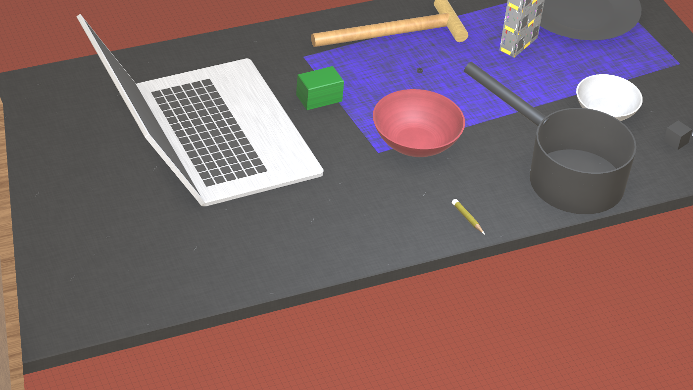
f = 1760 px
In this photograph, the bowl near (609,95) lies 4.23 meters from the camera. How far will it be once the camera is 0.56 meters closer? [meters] 3.67
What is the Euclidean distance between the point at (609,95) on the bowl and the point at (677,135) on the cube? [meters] 0.22
